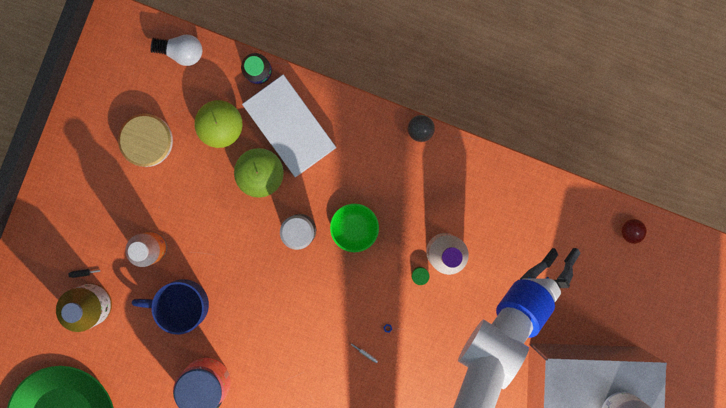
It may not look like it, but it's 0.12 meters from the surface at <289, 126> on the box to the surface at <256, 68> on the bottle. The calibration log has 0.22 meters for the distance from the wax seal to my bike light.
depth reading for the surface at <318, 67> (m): 3.51
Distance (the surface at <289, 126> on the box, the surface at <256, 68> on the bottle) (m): 0.12
